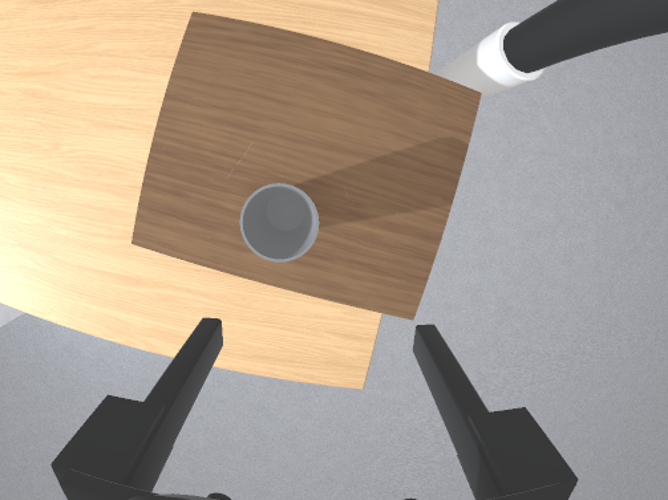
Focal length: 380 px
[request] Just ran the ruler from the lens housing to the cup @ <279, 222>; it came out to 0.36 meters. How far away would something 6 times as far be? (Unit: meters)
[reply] That comes to 2.16 meters.
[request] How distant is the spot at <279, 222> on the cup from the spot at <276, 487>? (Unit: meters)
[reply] I get 1.31 meters.
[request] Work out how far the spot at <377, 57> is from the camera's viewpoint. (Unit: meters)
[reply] The depth is 0.33 meters.
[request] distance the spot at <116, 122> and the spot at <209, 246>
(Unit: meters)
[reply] Straight line: 0.16 meters.
